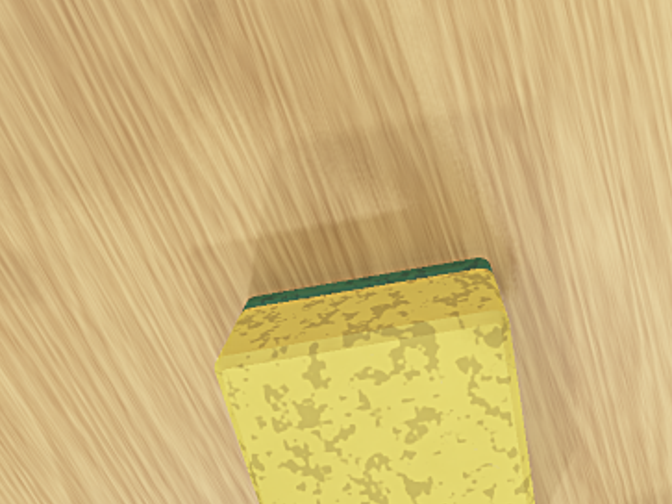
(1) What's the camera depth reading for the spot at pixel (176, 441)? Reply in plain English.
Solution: The z-distance from the camera to the spot at pixel (176, 441) is 187 millimeters.
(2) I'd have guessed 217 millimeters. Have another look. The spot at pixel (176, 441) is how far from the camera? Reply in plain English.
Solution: Measured from the camera, the spot at pixel (176, 441) is 187 millimeters away.
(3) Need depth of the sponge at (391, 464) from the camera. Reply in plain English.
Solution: Relative to the camera, the sponge at (391, 464) sits at a depth of 145 millimeters.
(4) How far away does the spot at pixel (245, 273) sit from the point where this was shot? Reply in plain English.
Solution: The spot at pixel (245, 273) is at a depth of 168 millimeters.
